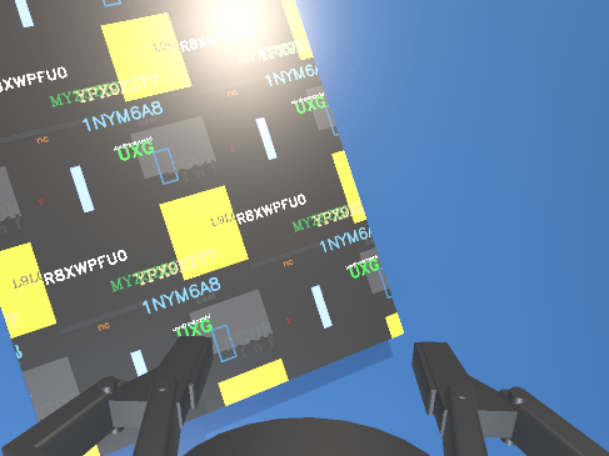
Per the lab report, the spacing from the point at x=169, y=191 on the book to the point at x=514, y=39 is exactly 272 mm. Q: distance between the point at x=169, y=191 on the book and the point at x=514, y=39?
272 mm.
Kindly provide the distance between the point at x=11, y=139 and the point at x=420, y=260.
251 mm.
